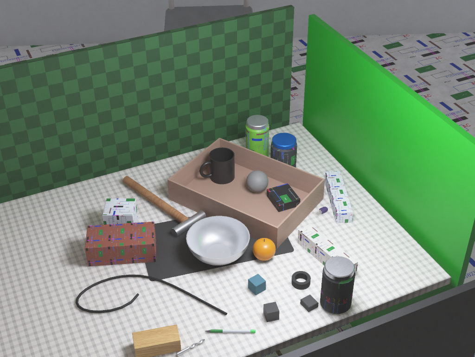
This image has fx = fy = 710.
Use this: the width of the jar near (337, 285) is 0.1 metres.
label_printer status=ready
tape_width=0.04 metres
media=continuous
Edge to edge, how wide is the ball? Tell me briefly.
The physical width of the ball comes out to 0.08 metres.
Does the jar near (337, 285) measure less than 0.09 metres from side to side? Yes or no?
No.
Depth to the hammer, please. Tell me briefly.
The depth of the hammer is 2.69 metres.
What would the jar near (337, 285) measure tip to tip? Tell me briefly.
The overall length of the jar near (337, 285) works out to 0.19 metres.
